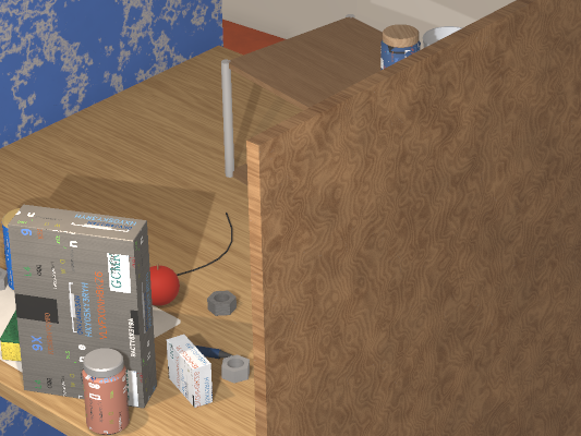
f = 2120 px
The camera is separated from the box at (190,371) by 3.01 m.
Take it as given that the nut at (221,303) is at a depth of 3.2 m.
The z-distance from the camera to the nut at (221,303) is 3.2 m.
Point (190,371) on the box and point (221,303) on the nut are 0.24 m apart.
